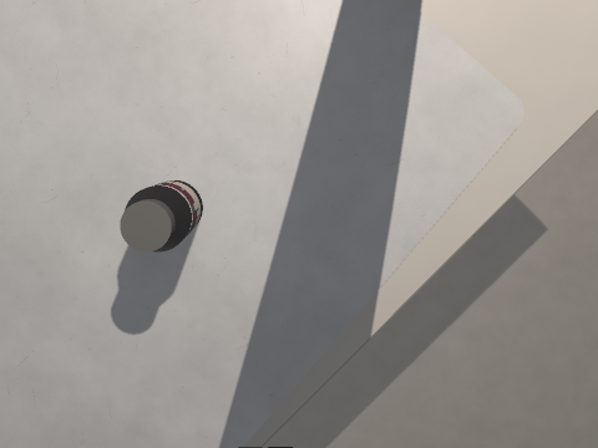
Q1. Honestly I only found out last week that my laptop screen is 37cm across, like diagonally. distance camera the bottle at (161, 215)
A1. 30.6cm

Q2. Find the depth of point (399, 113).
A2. 40.7cm

